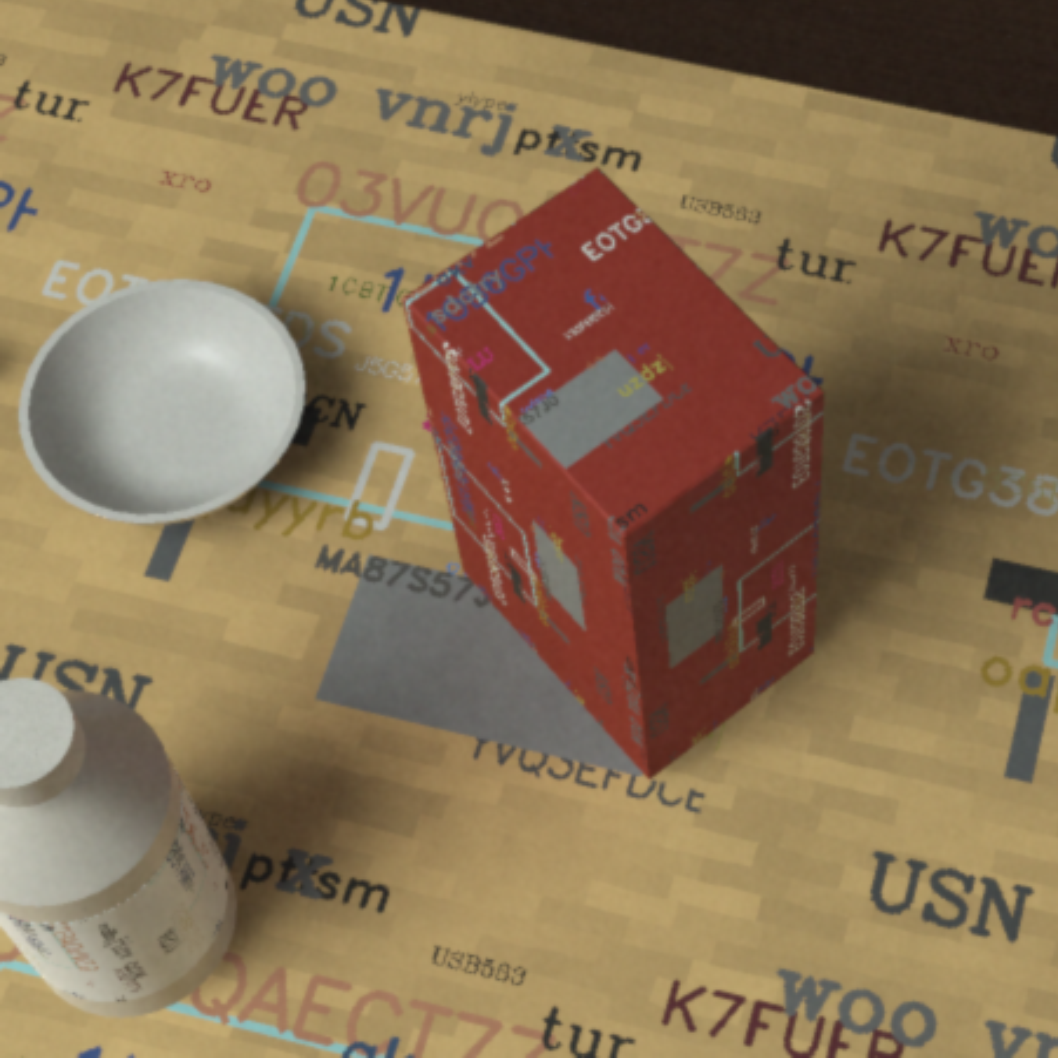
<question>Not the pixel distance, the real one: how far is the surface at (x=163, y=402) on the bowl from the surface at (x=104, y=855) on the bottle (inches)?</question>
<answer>8.7 inches</answer>
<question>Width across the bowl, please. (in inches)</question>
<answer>3.5 inches</answer>
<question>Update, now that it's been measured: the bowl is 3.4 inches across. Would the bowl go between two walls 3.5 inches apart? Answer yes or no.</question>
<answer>Yes</answer>
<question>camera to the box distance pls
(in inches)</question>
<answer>24.3 inches</answer>
